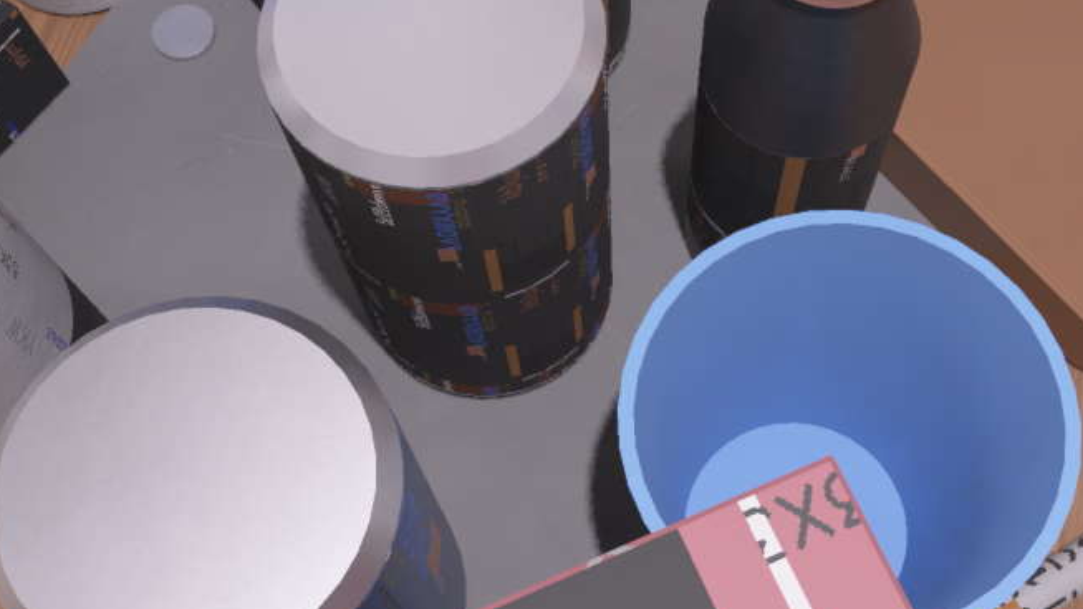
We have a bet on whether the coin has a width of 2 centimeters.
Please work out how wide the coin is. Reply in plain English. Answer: For the coin, the width is 1.8 centimeters.
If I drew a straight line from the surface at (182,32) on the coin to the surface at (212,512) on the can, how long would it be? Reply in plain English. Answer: The surface at (182,32) on the coin and the surface at (212,512) on the can are 20.9 centimeters apart.
